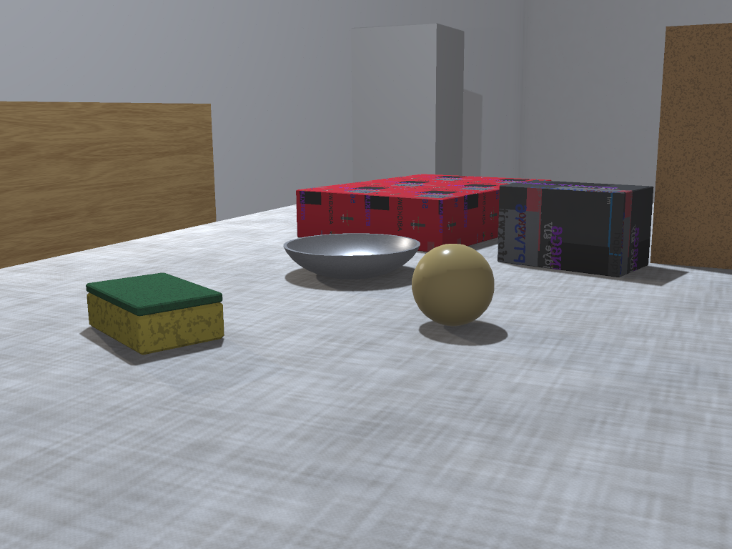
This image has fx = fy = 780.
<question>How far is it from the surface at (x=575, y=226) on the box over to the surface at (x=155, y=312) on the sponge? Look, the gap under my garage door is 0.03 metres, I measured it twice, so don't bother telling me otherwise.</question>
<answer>0.4 metres</answer>
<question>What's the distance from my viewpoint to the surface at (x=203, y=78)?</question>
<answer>3.789 metres</answer>
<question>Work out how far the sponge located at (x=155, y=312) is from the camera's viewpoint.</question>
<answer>0.479 metres</answer>
